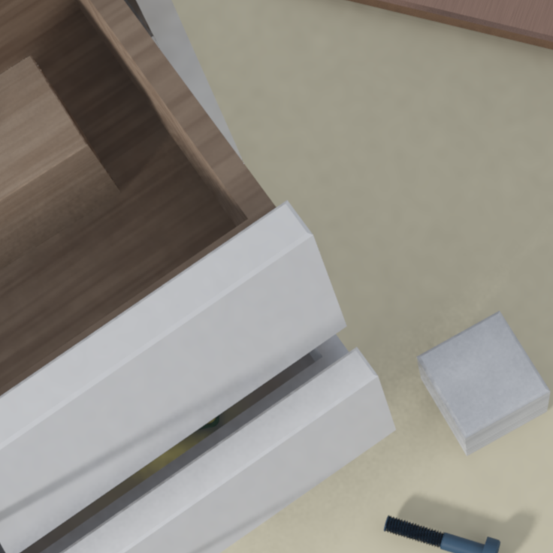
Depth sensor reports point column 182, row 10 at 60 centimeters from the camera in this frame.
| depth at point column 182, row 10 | 60 centimeters. |
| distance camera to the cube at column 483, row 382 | 48.7 centimeters. |
